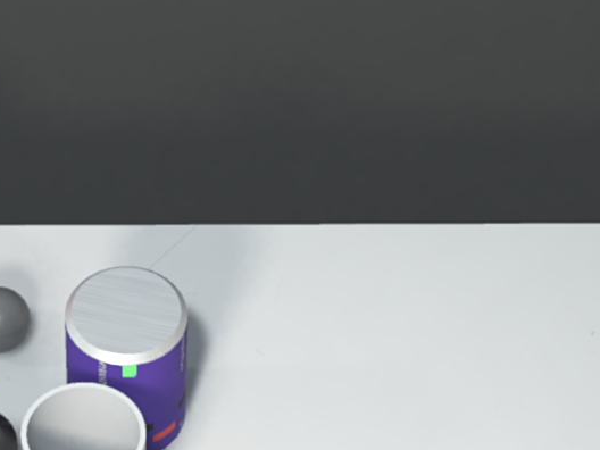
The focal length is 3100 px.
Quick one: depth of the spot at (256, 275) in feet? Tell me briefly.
Depth: 6.6 feet.
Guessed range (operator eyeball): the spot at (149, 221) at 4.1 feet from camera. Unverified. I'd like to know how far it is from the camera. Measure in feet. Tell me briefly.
Roughly 8 feet.
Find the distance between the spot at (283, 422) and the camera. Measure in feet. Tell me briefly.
Looks like 6.4 feet.
